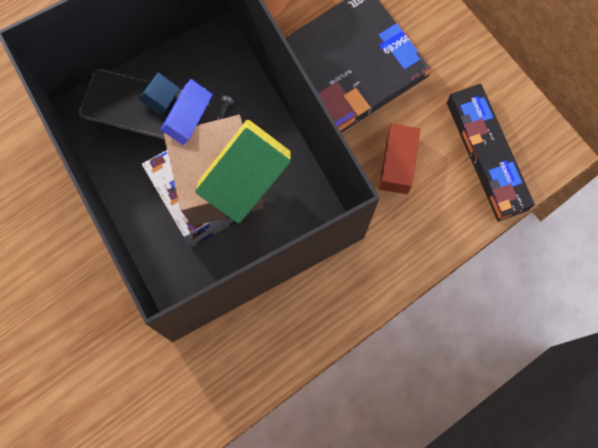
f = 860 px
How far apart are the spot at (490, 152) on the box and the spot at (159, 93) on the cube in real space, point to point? around 45.8cm
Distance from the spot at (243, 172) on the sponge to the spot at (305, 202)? around 22.8cm
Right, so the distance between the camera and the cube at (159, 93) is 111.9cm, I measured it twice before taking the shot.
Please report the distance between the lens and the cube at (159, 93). 111.9cm
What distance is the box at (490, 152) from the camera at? around 119.4cm
